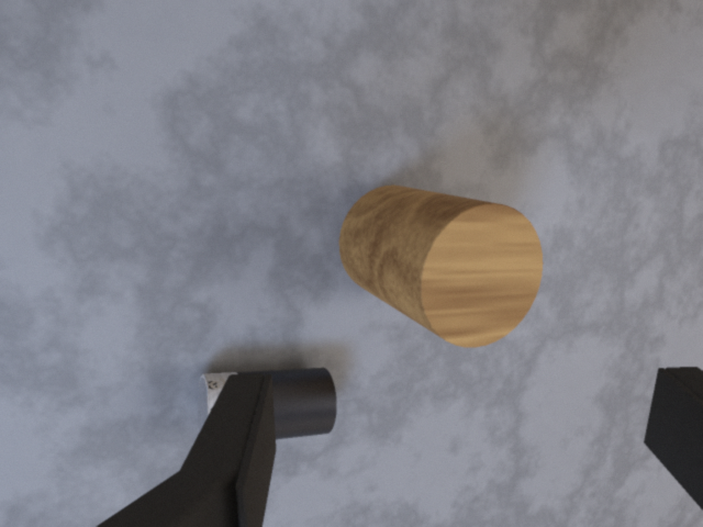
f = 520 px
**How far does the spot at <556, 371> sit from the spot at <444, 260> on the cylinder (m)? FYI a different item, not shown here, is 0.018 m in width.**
0.202 m

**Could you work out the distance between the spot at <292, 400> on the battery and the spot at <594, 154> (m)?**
0.236 m

